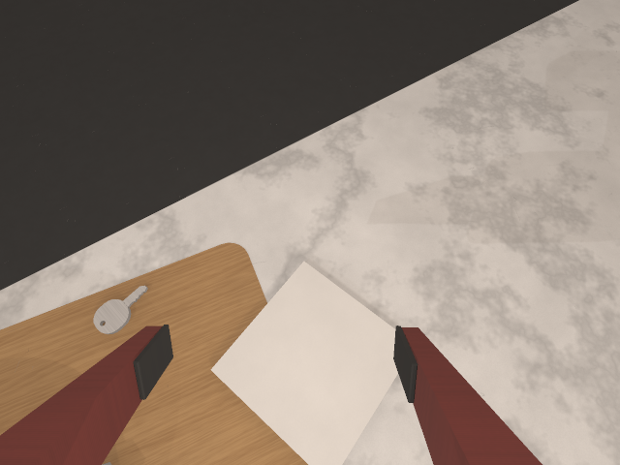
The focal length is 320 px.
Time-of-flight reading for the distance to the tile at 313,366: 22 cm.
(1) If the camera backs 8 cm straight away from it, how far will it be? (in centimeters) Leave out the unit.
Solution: 30
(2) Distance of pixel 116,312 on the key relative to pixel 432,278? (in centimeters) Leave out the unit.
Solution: 24.2
